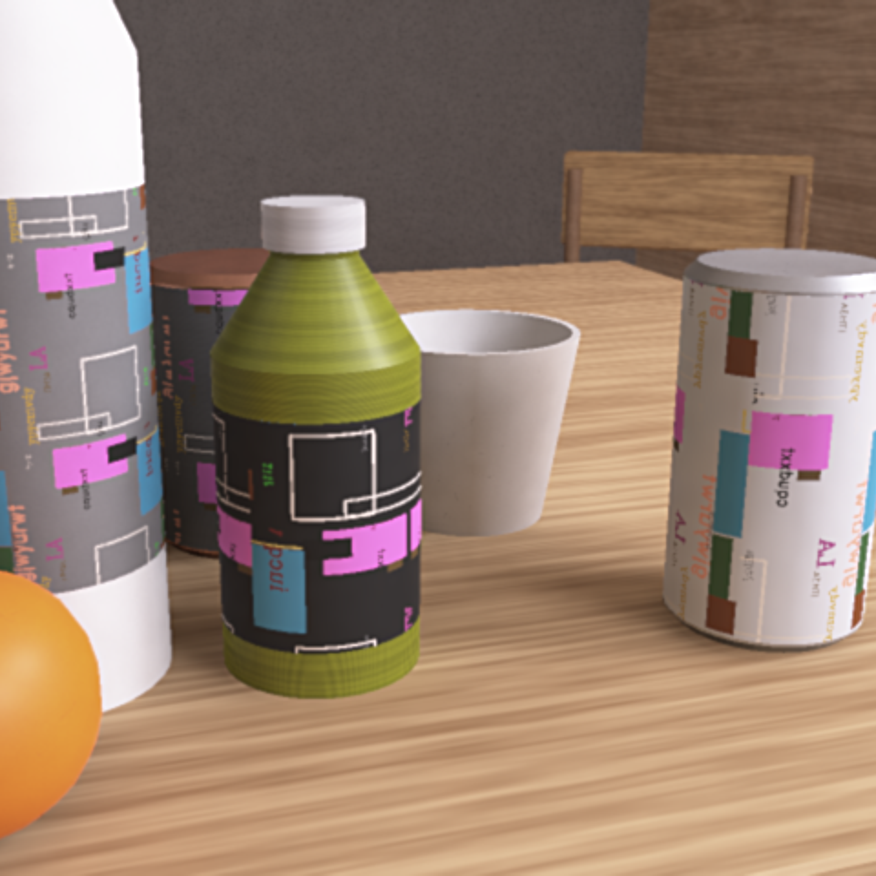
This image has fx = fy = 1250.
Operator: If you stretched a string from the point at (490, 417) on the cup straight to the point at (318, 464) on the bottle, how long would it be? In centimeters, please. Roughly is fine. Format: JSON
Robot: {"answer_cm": 14}
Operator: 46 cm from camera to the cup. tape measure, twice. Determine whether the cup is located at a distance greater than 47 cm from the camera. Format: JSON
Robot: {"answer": false}
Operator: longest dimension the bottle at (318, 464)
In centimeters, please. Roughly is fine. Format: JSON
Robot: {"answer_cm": 14}
